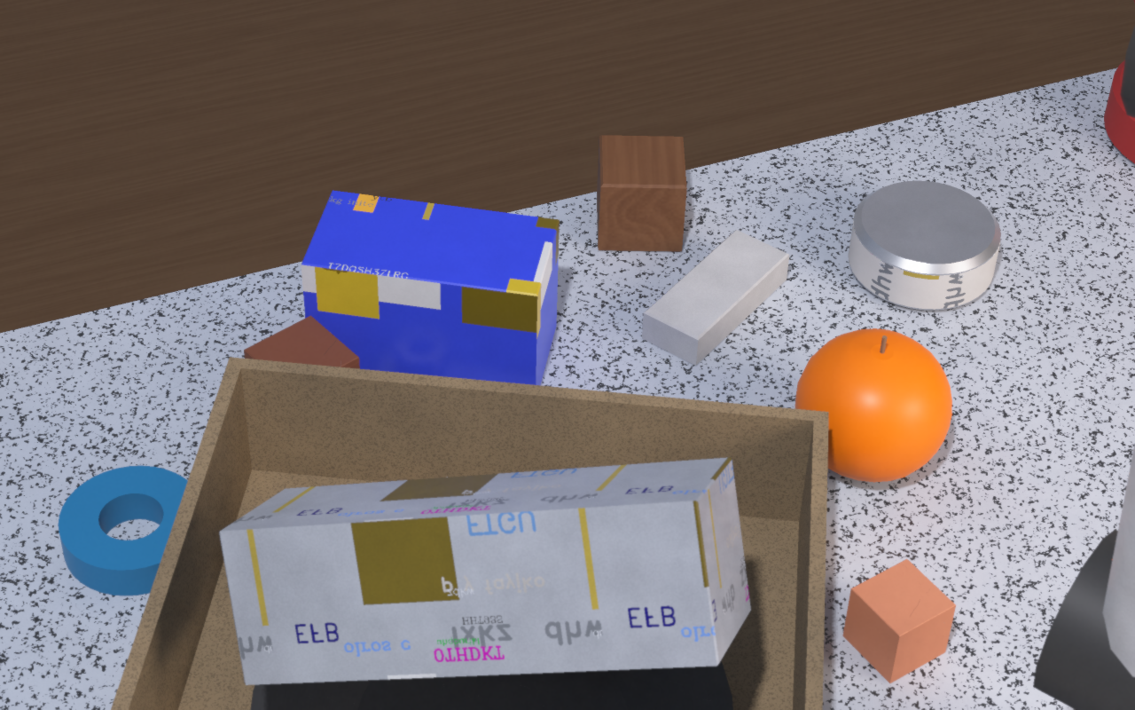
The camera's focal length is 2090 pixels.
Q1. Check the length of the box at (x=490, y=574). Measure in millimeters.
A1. 219 mm

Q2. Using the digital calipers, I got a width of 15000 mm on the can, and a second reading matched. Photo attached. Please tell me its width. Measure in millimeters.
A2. About 83 mm, going by the photo. Is 15000 mm a typo?

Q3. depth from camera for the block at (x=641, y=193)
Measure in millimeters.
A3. 1208 mm

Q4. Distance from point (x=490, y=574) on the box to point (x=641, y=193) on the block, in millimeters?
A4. 400 mm

